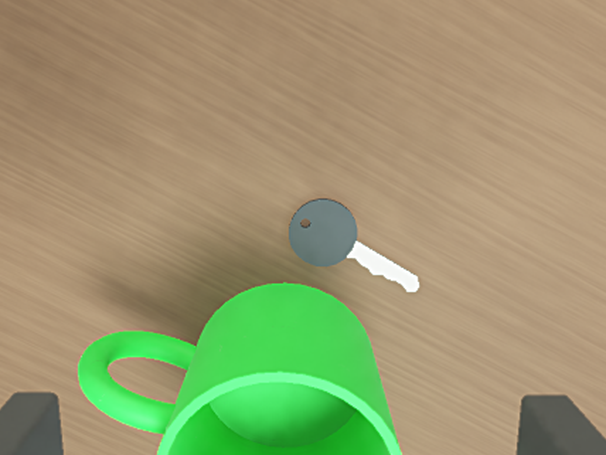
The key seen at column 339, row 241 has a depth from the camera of 26 cm.
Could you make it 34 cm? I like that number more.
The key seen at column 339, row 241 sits 26 cm from the camera.
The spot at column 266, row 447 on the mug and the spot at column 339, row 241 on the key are 10 cm apart.
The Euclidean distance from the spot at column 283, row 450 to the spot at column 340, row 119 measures 14 cm.
